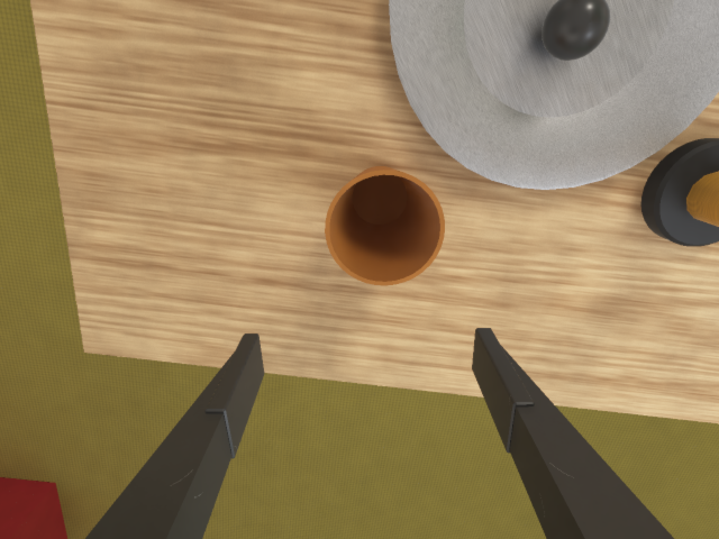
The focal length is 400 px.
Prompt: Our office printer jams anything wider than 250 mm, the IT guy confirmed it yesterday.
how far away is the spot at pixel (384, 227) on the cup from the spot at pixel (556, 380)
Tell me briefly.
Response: Around 253 mm, point to point.

